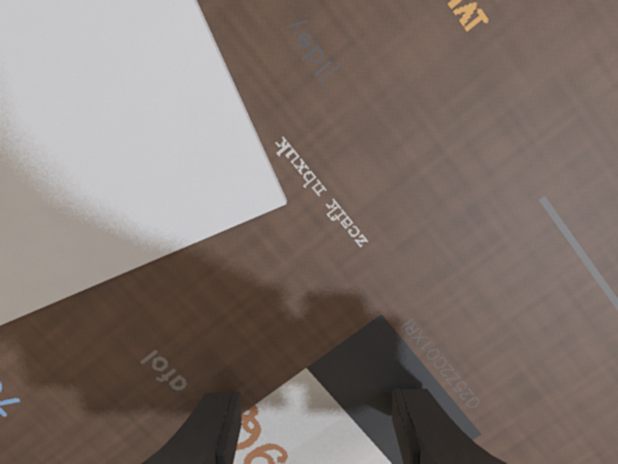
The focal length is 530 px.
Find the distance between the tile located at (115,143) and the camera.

115 mm

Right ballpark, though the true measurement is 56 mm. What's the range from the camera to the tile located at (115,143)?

56 mm

